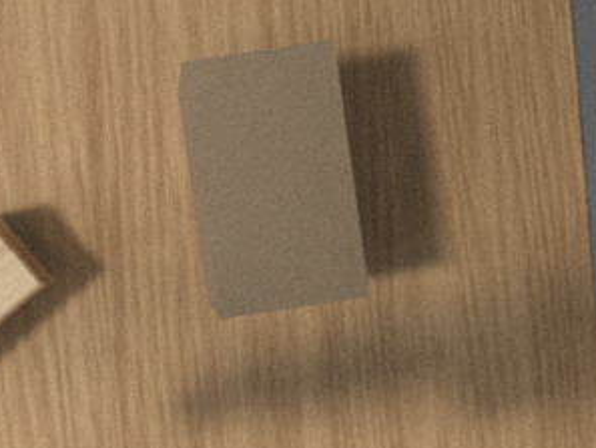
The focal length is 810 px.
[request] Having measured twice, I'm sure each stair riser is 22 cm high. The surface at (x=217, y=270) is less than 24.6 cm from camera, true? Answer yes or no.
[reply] yes
